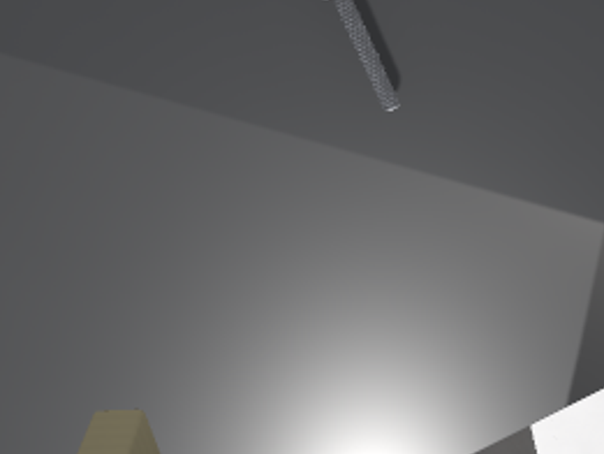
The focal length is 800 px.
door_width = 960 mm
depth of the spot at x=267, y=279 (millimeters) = 299
